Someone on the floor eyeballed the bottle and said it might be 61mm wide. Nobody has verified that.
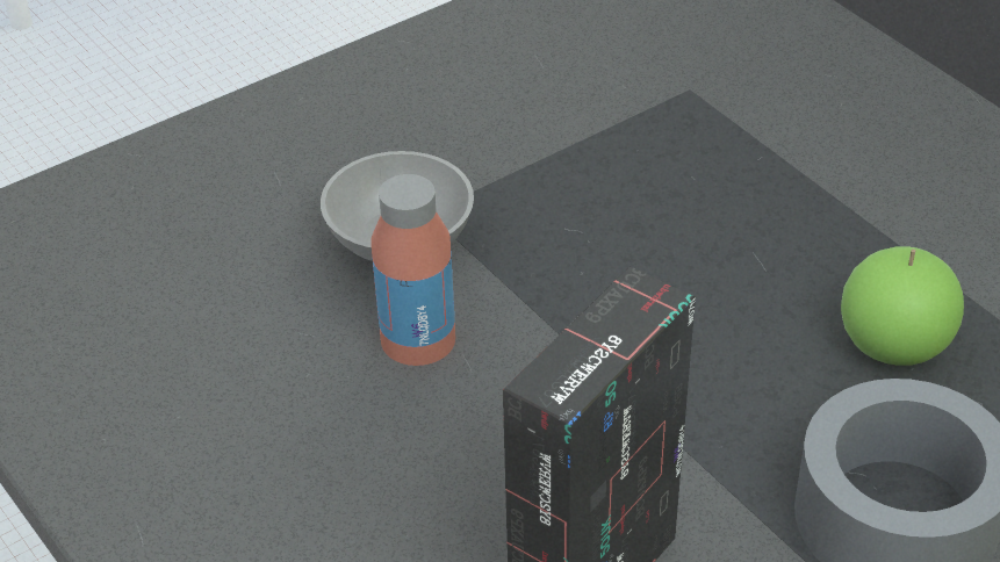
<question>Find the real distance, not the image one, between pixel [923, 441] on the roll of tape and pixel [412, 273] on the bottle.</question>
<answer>About 289mm</answer>
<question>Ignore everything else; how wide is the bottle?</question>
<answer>About 43mm</answer>
